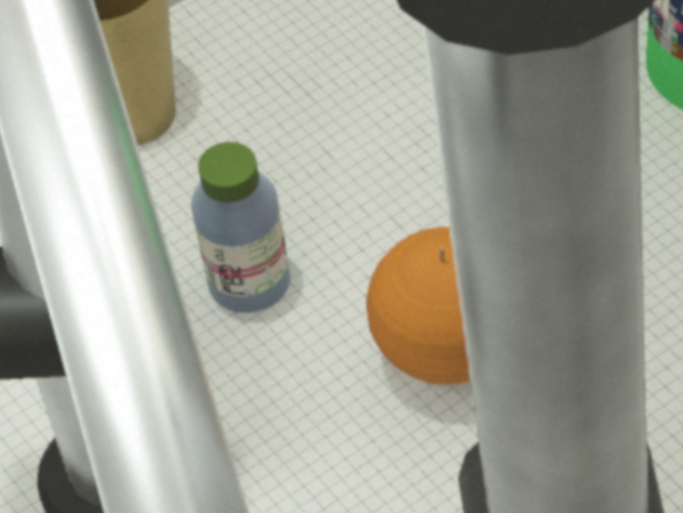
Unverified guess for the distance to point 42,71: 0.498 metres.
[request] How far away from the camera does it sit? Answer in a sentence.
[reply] The distance from the camera to point 42,71 is 0.821 metres.
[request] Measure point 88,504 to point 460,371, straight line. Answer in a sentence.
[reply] The straight-line distance between point 88,504 and point 460,371 is 0.196 metres.
